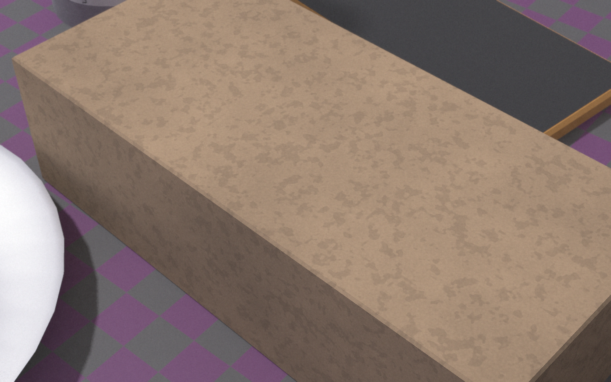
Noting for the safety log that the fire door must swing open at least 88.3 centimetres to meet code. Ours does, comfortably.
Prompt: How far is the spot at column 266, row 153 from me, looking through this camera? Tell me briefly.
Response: The spot at column 266, row 153 is at a depth of 28.5 centimetres.

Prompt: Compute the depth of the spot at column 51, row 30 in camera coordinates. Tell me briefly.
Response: Along the camera's viewing axis, the spot at column 51, row 30 is 43.1 centimetres out.

